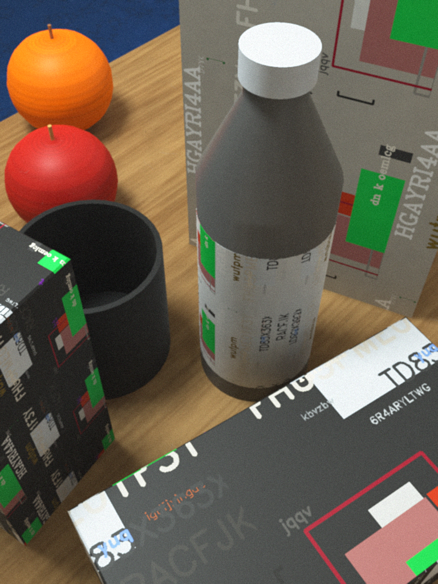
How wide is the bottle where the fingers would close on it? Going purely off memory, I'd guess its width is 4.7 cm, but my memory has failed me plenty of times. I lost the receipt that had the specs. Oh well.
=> around 6.1 cm
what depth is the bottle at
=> around 26.6 cm
